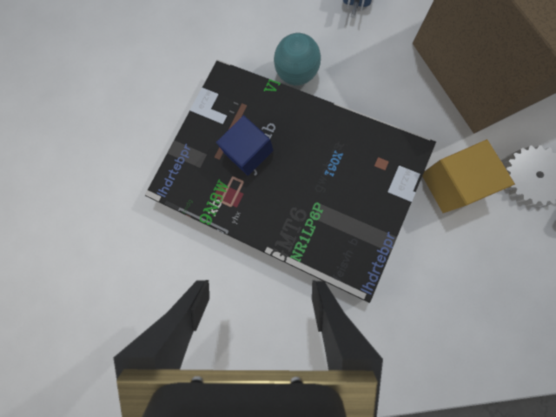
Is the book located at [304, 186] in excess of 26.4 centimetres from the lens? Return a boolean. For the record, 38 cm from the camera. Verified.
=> True
